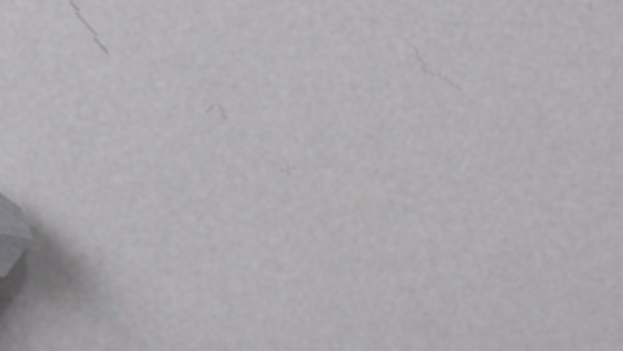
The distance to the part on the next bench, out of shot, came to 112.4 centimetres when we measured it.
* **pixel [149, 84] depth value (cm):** 10.6
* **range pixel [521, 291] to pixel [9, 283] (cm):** 7
